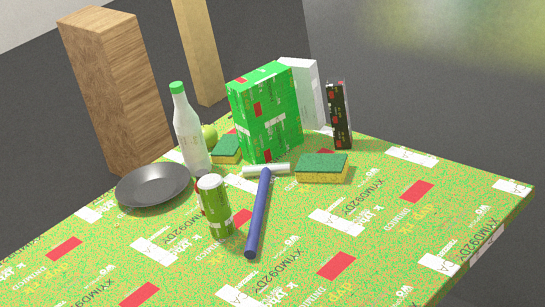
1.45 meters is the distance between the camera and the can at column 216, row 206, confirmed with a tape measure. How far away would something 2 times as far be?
That comes to 2.9 meters.
